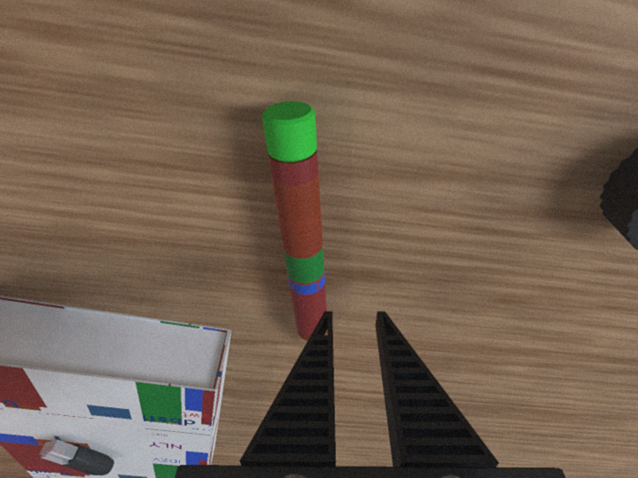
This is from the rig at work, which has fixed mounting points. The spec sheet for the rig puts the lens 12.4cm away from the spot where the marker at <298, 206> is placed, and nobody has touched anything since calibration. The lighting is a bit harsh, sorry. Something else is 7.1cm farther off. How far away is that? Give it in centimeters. 19.5cm
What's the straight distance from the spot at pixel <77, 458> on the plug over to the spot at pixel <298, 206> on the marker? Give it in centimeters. approximately 22.9cm
